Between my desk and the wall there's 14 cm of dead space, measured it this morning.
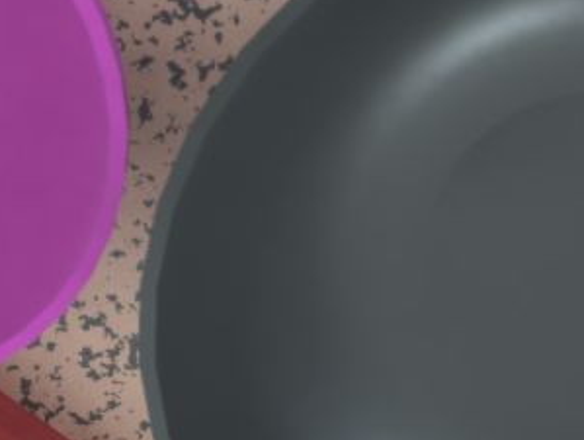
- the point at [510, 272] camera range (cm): 24.5
